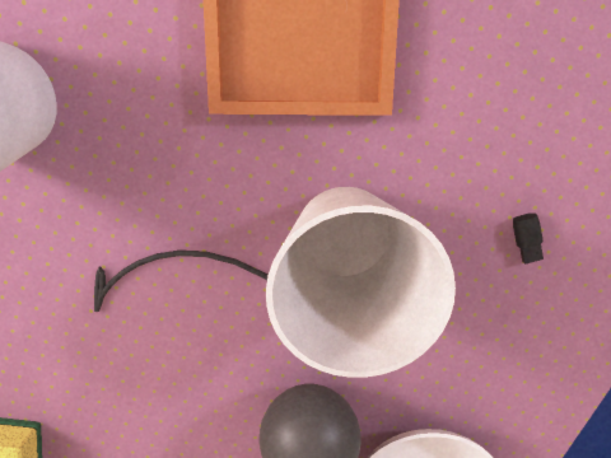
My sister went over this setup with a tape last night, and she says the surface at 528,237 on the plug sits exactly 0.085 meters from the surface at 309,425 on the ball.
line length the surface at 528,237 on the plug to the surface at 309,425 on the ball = 0.085 meters.
